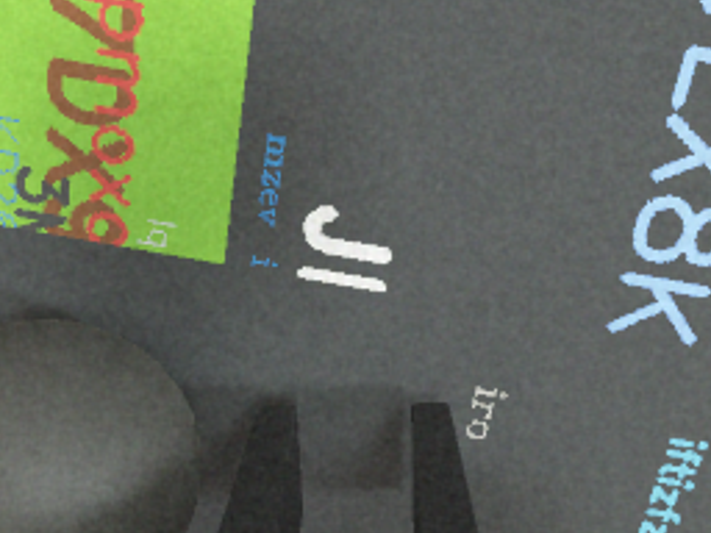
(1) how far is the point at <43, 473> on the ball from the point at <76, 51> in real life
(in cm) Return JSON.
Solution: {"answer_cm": 5.5}
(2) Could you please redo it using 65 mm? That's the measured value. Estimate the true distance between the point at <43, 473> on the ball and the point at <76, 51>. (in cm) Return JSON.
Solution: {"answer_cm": 6.5}
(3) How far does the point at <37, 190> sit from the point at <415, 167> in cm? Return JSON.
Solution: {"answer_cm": 6.1}
